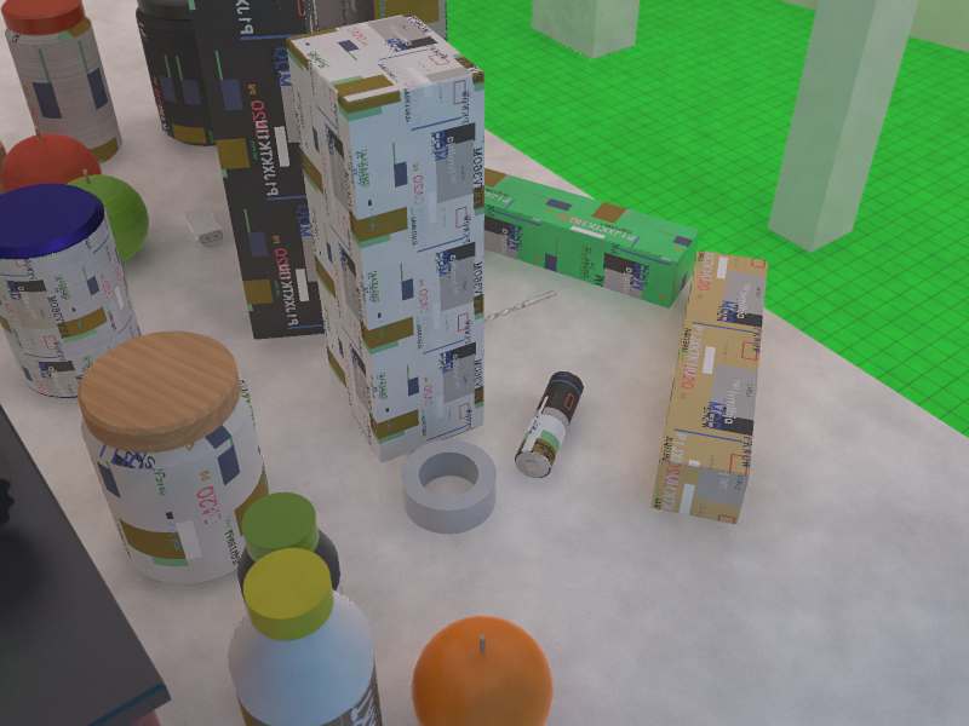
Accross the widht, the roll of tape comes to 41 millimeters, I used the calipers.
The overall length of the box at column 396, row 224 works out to 192 millimeters.
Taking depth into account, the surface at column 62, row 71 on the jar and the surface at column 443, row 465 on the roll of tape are 378 millimeters apart.
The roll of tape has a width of 41 millimeters.
